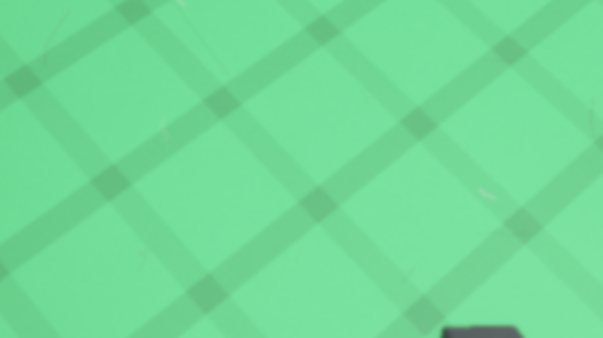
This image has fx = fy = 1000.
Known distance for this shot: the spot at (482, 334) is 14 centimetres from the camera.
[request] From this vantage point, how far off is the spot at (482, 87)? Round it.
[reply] 26 centimetres
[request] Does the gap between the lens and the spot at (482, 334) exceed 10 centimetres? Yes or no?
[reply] yes
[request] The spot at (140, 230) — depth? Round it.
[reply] 23 centimetres
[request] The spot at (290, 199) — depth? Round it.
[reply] 24 centimetres
